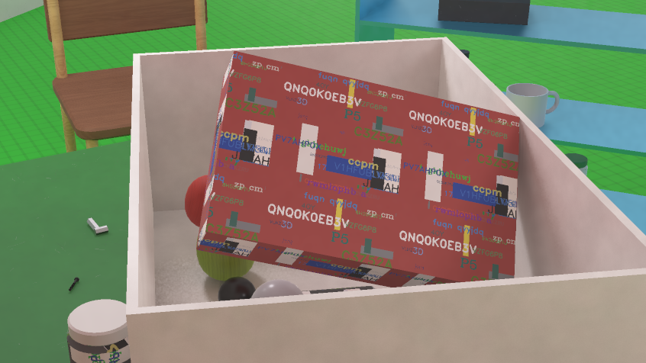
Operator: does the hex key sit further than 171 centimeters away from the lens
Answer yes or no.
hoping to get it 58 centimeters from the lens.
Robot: no
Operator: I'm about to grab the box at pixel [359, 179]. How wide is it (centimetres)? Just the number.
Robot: 19
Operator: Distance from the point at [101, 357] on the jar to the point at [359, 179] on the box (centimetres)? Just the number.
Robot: 29
